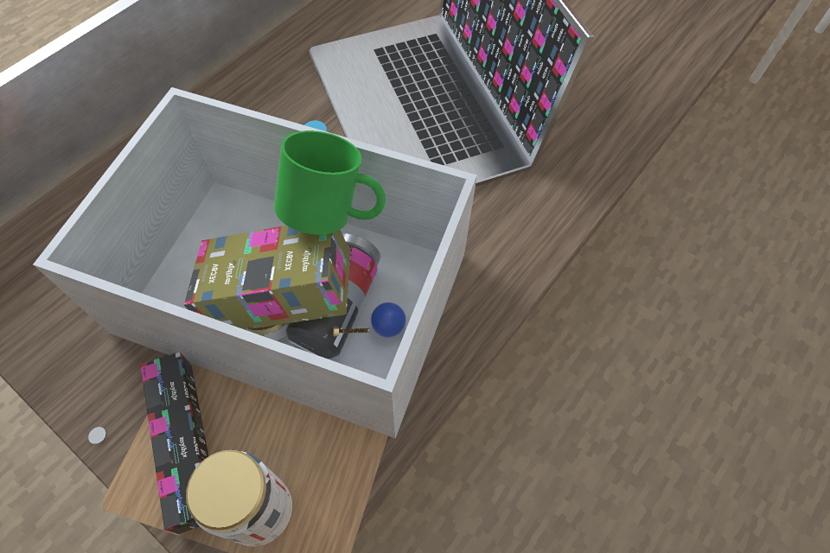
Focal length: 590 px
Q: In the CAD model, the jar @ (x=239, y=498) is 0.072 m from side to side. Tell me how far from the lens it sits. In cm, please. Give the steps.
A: Real size = 7.2 cm (from the question)
Edges: (225, 538), (254, 456)
Size in pixels = sqrt((254 - 225)^2 + (538 - 456)^2) = 87 px
Distance = focal length * real size / size in pixels = 590 * 7.2 / 87 = 48.8 cm
